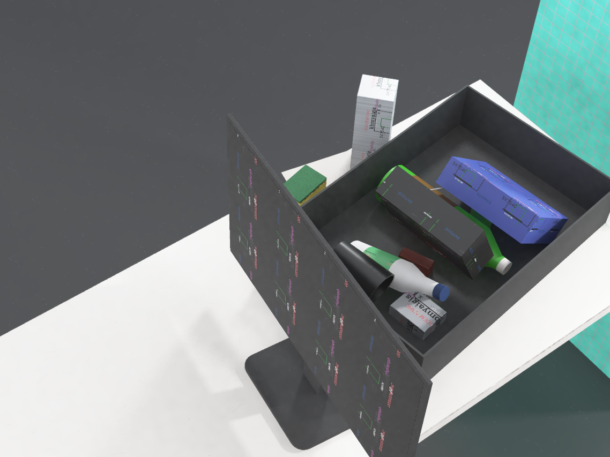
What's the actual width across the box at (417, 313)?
0.09 meters
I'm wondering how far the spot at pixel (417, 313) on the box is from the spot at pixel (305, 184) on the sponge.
0.38 meters
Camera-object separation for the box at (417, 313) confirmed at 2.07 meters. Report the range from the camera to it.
2.07 meters
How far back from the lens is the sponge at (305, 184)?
2.27 meters
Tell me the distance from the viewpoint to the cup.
2.01 meters
